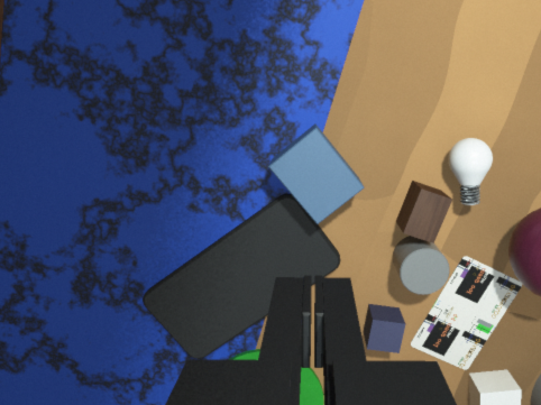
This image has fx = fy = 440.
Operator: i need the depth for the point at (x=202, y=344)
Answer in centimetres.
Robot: 35.3 cm
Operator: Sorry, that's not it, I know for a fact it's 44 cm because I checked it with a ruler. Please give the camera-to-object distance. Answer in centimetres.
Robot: 44 cm
